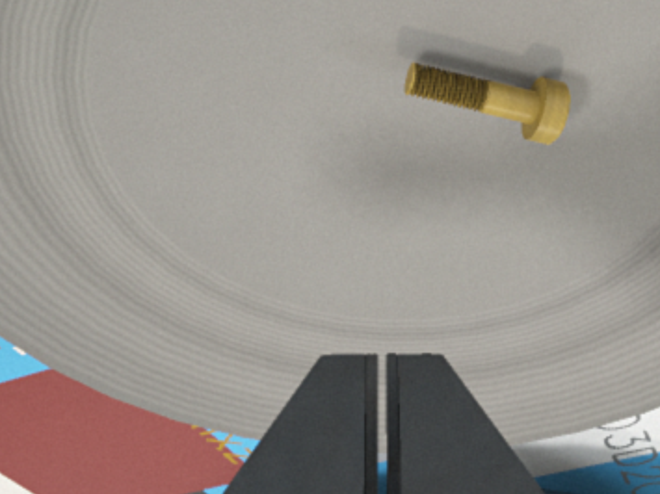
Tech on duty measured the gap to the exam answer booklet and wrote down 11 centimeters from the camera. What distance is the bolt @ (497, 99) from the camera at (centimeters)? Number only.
16.8
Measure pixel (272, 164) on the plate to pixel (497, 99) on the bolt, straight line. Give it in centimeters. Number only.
4.9
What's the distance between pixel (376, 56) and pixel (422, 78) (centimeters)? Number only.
1.1
